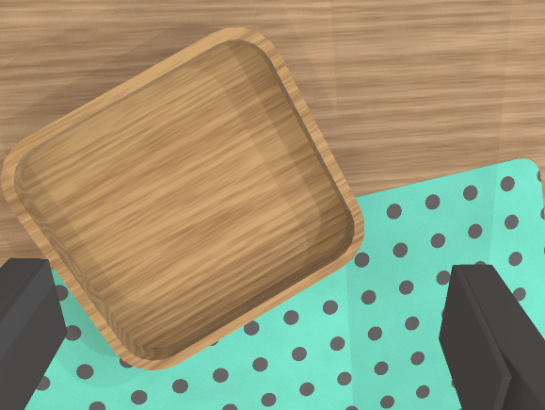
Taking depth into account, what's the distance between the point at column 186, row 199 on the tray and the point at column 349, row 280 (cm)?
Roughly 8.8 cm.
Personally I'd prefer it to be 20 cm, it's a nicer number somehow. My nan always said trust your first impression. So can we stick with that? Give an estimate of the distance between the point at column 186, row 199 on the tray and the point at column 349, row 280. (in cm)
The distance is about 8.8 cm.
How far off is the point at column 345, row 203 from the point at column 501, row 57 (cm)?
Estimated: 10.3 cm.
